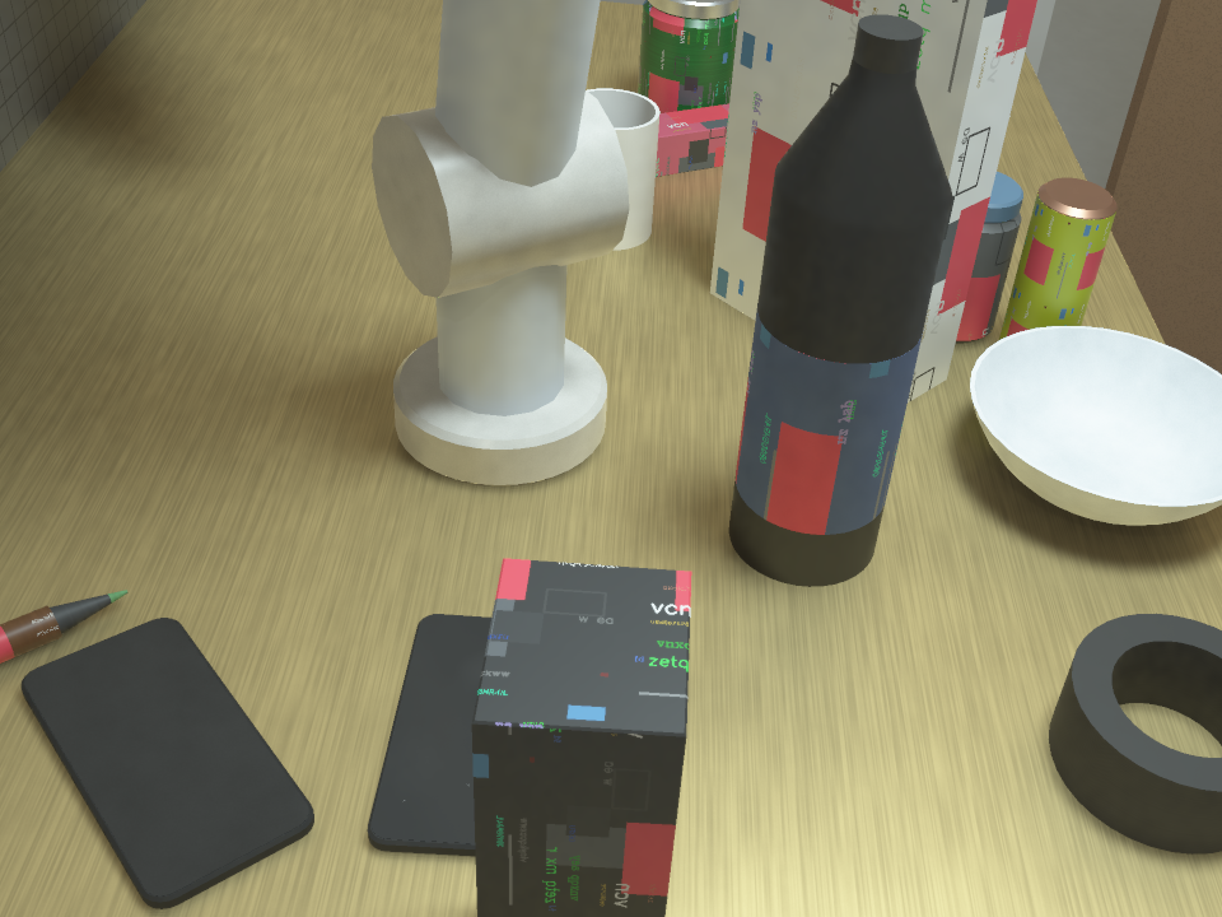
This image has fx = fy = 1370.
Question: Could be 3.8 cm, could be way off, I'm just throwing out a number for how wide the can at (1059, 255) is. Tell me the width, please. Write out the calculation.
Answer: Depth ~ 92.4 cm
Endpoints: (1021, 255), (1096, 274)
Span in pixels = sqrt((1096 - 1021)**2 + (274 - 255)**2) = 77 px
Actual span = depth * span in pixels / focal length = 92.4 * 77 / 1370 = 5.2 cm
